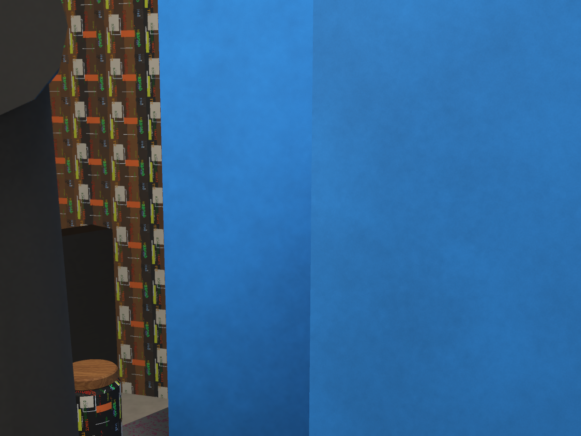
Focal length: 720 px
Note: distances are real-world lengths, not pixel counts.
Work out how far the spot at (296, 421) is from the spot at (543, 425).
A straight line from the spot at (296, 421) to the spot at (543, 425) would be 516mm long.
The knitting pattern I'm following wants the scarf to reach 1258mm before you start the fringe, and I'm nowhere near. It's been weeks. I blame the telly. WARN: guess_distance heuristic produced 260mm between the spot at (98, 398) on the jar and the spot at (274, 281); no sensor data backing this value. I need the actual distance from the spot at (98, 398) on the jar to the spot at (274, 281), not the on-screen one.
A straight line from the spot at (98, 398) on the jar to the spot at (274, 281) would be 257mm long.
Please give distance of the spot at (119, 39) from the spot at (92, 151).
Going straight from the spot at (119, 39) to the spot at (92, 151) covers 525mm.
